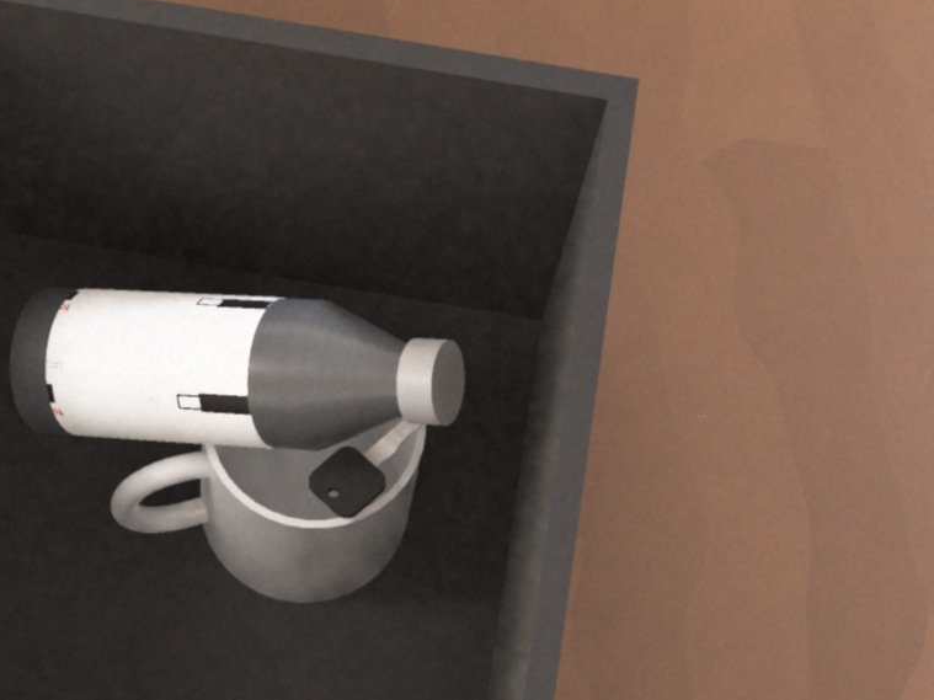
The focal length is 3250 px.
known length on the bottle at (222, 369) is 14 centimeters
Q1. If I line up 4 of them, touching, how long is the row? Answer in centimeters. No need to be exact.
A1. It works out to 56 centimeters.

